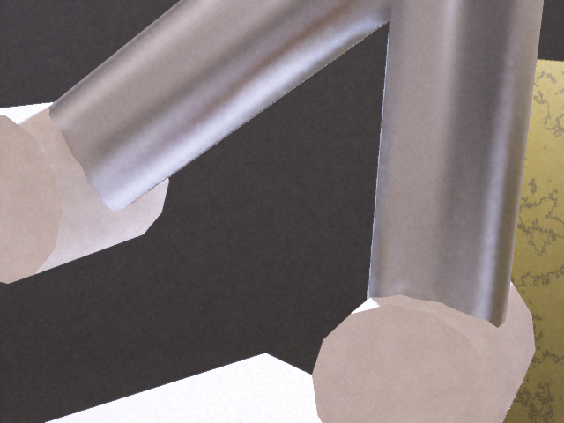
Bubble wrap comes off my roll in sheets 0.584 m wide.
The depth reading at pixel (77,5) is 2.742 m.
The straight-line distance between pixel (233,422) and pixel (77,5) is 2.255 m.
